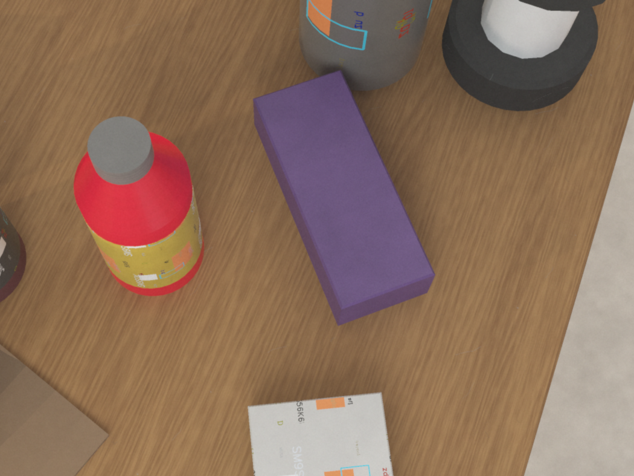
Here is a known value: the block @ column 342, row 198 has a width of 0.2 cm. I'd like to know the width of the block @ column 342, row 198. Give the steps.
0.2 cm can't be right, so I'll go by the picture.
Distance ≈ 56.8 cm
Edge pixels: (292, 215), (389, 175)
Size in the image = √((389 − 292)² + (215 − 175)²) = 105 px
Focal length ≈ 970 px
True size = distance × size in the image / focal length = 56.8 × 105 / 970 = 6.1 cm
